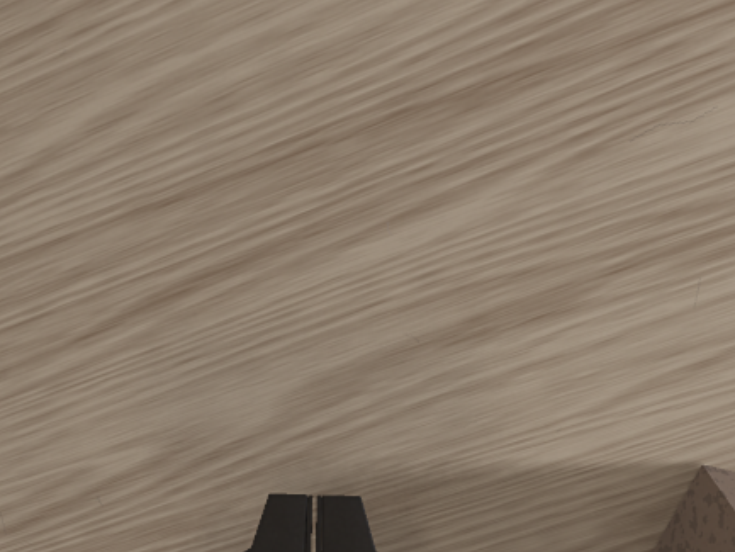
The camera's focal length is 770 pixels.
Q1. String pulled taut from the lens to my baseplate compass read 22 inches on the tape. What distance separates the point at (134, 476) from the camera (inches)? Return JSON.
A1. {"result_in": 7.4}

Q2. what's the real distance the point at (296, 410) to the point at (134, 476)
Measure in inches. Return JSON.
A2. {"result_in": 1.8}

